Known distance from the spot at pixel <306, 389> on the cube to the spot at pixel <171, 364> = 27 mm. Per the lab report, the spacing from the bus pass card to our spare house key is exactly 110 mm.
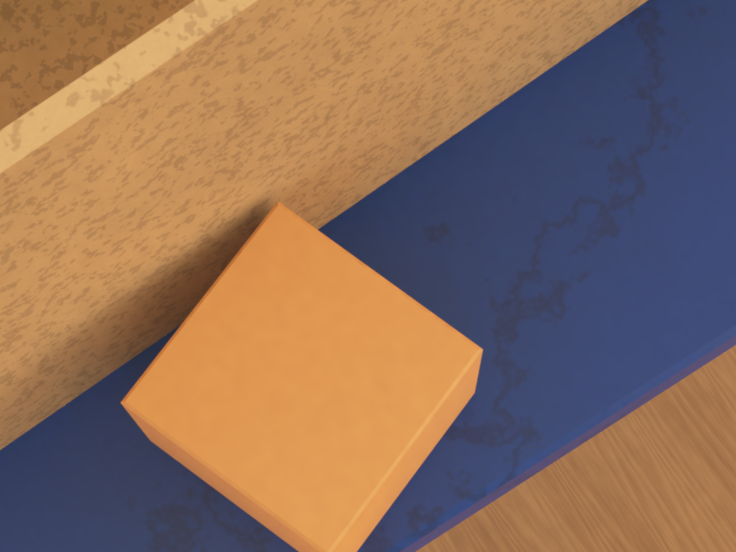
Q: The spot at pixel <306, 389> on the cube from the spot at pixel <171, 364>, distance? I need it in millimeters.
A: 27
